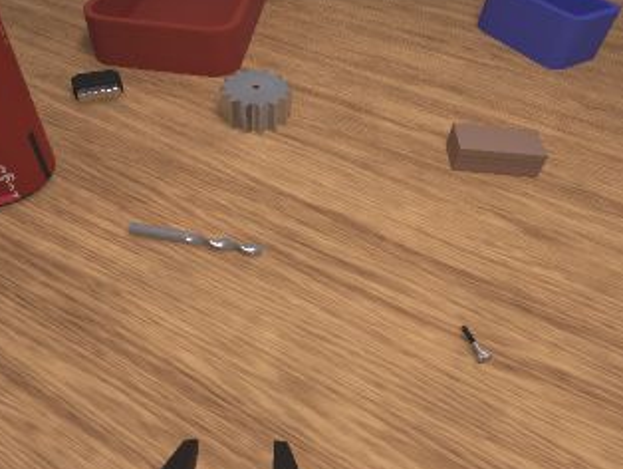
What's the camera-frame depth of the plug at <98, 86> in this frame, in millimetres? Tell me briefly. The scene depth at the plug at <98, 86> is 353mm.
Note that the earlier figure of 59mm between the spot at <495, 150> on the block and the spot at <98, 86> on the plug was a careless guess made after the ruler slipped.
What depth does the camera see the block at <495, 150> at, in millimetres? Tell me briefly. The block at <495, 150> is at a depth of 325mm.
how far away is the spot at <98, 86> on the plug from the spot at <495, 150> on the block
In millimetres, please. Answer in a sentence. The straight-line distance between the spot at <495, 150> on the block and the spot at <98, 86> on the plug is 288mm.
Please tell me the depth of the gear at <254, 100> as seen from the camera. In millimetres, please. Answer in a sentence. The camera sees the gear at <254, 100> at a depth of 335mm.
